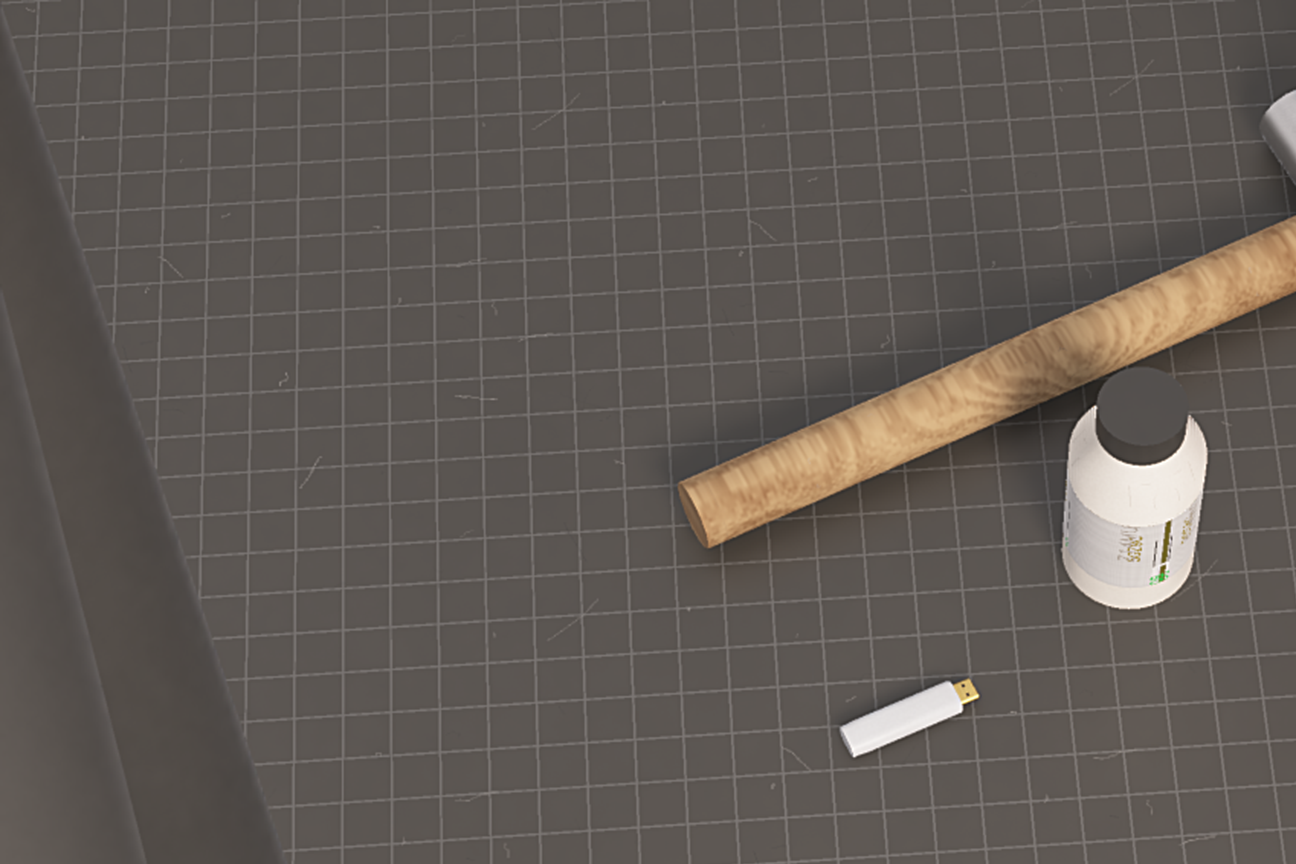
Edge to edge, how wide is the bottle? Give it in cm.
4.5cm
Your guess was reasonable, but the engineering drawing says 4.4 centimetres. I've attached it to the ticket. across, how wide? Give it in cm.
4.4cm
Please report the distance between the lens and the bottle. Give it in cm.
114.2cm
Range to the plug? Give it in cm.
117.8cm
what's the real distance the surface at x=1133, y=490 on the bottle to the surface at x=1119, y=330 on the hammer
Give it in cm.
10.5cm
